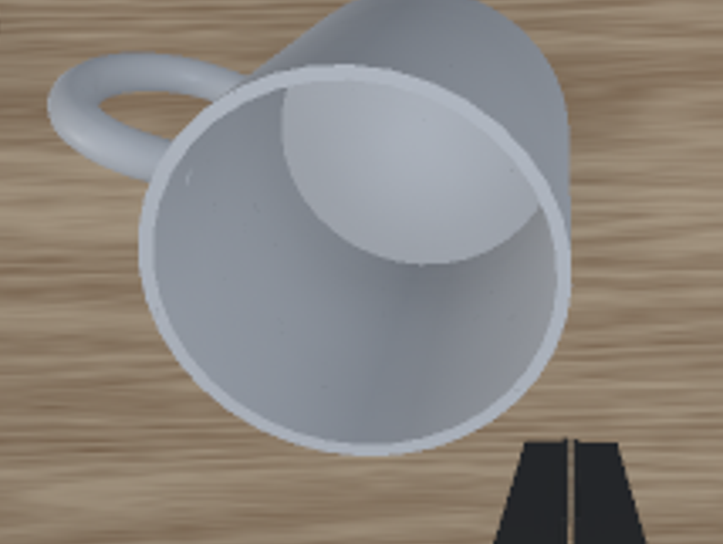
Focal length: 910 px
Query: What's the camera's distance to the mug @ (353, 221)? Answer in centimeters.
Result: 28.5cm.
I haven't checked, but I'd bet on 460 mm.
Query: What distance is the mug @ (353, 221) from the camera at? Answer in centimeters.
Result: 28.5cm.
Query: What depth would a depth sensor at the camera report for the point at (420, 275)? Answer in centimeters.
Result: 28cm.
